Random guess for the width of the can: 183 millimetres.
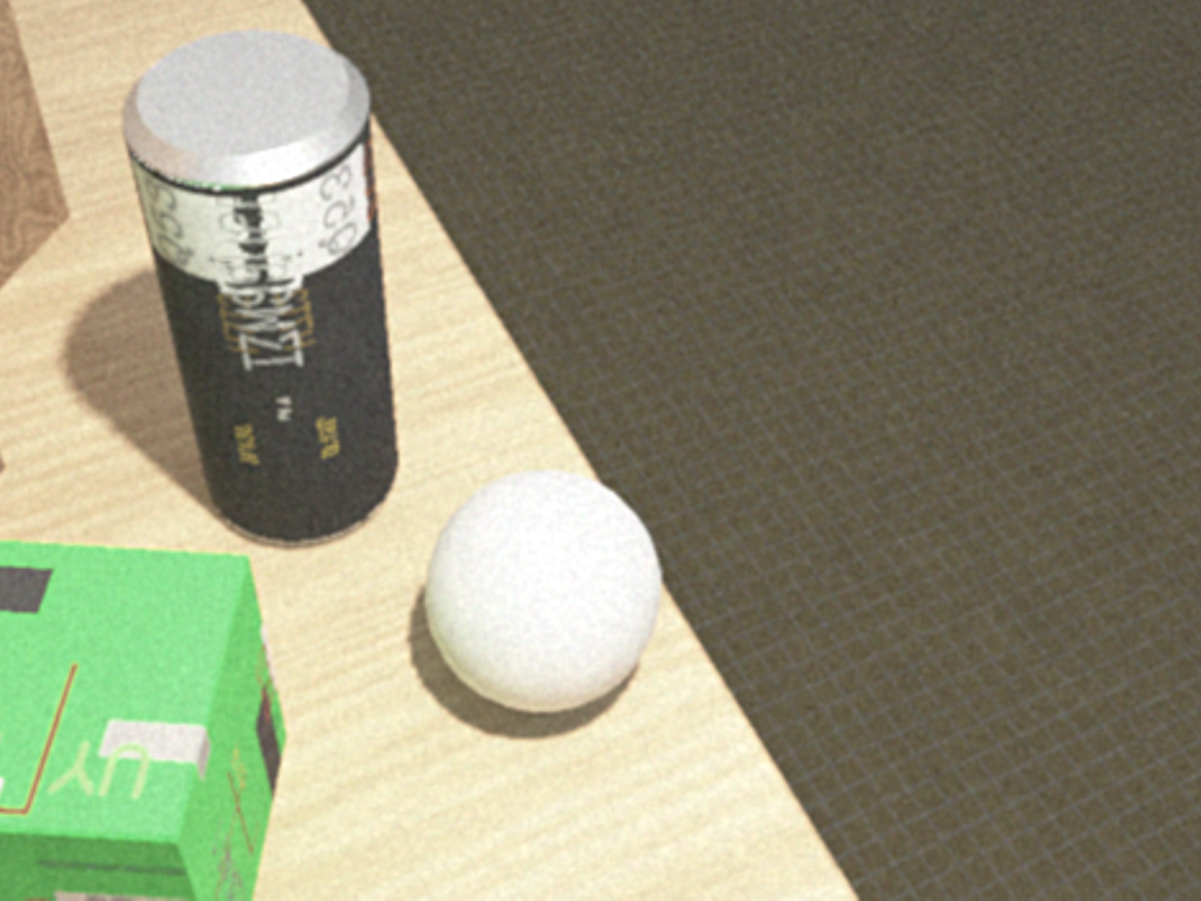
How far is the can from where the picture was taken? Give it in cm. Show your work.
Real size ≈ 5.1 cm
Edge pixels: (164, 311), (381, 261)
Apparent size = √((381 - 164)² + (311 - 261)²) = 223 px
Focal length ≈ 1470 px
Distance = focal length · real size / apparent size = 1470 · 5.1 / 223 = 33.6 cm
